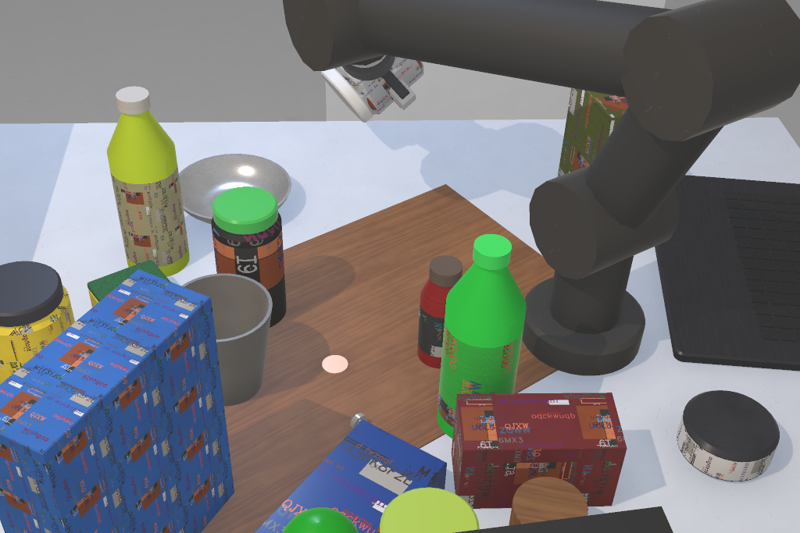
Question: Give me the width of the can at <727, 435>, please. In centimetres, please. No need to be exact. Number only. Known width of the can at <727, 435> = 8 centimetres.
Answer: 8

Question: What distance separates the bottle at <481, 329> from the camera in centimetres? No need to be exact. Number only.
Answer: 79

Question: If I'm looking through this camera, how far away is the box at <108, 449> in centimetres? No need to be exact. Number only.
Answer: 63

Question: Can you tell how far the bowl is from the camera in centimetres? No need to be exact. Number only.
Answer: 114

